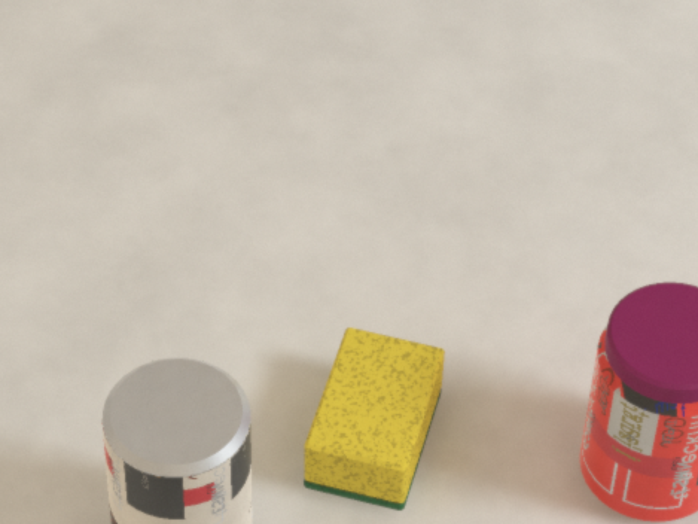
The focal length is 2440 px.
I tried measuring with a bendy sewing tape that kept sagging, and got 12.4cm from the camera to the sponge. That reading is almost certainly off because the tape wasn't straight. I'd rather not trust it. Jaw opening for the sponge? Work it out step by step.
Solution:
Distance: about 130.0 cm
Edges: (320, 401), (426, 434)
Size in pixels = sqrt((426 - 320)^2 + (434 - 401)^2) = 111 px
True size = distance * size in pixels / focal length = 130.0 * 111 / 2440 = 5.9 cm
